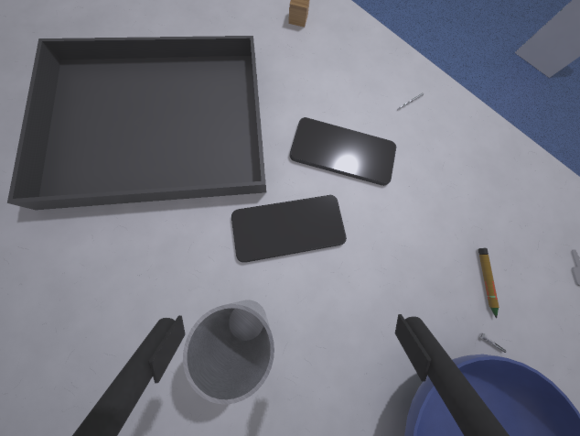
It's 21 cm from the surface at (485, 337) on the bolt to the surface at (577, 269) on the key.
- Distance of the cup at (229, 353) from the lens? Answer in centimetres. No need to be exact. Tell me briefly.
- That's 26 cm.
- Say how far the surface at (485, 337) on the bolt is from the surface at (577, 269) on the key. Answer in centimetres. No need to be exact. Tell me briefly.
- 21 cm
